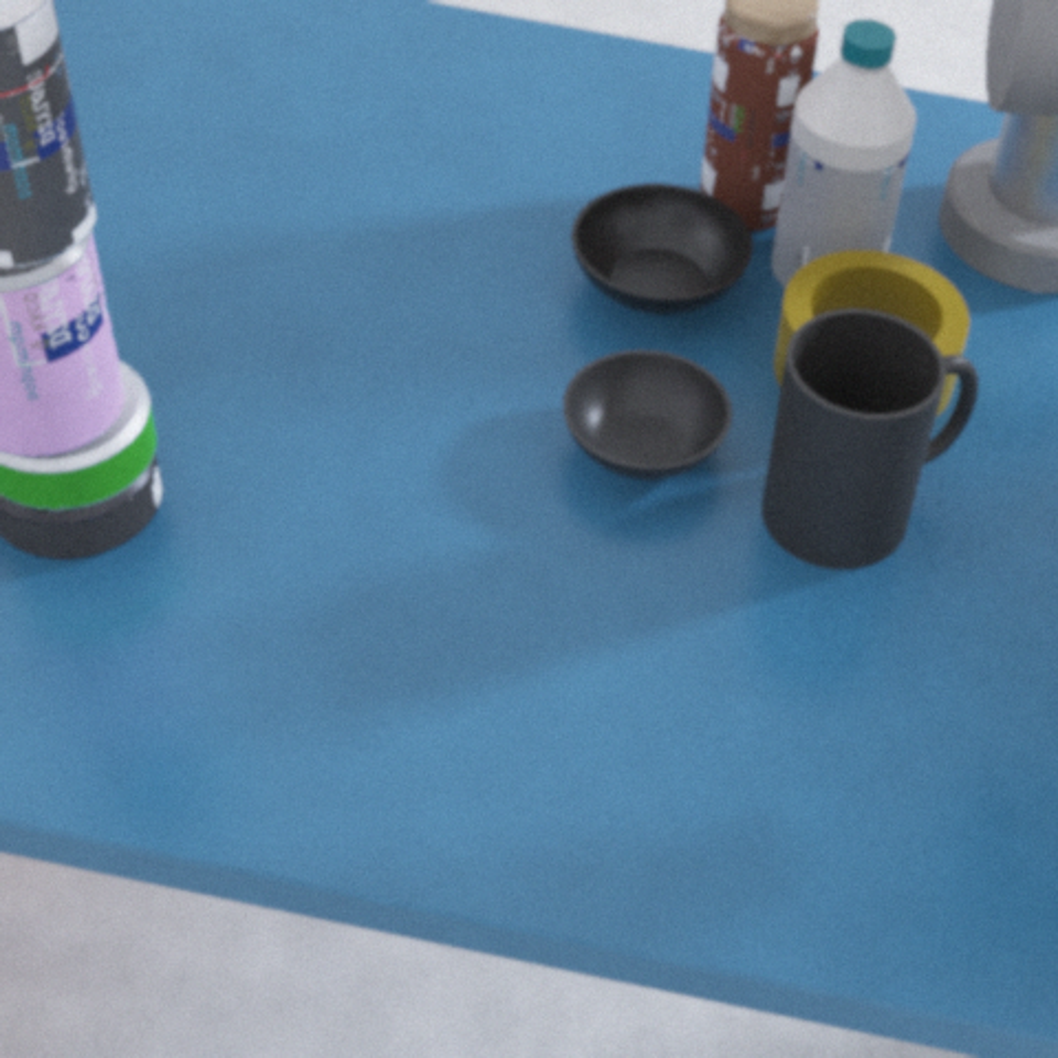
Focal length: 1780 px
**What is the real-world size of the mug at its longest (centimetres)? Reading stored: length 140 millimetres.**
14 cm.

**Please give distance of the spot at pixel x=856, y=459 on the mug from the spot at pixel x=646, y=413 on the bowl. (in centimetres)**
17.1 cm.

